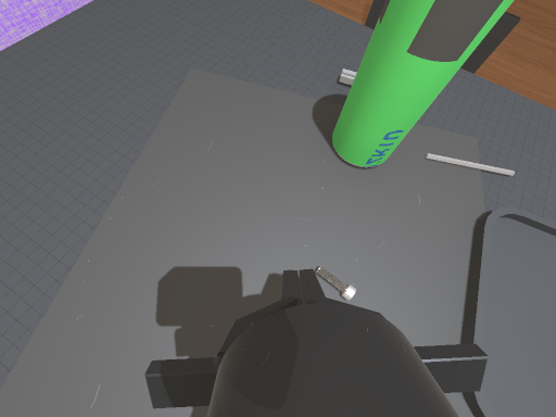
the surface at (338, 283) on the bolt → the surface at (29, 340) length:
191 millimeters
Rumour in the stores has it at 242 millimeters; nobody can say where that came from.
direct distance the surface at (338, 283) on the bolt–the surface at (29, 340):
191 millimeters
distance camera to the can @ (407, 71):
134 millimeters
